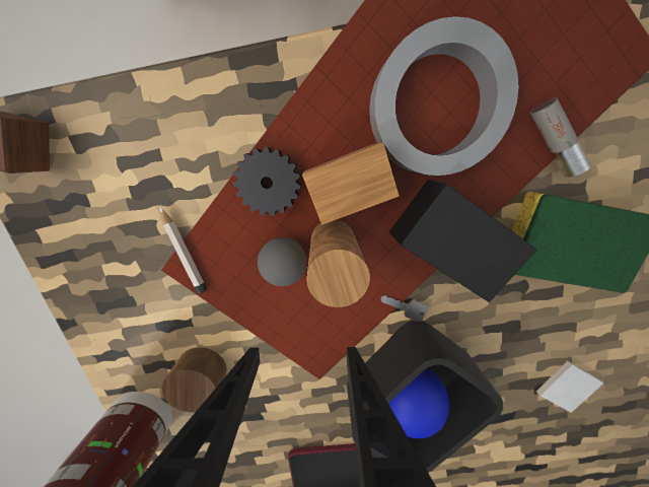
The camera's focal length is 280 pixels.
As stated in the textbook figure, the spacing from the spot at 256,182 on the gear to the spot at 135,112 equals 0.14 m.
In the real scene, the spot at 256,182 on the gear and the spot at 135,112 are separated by 0.14 m, point to point.
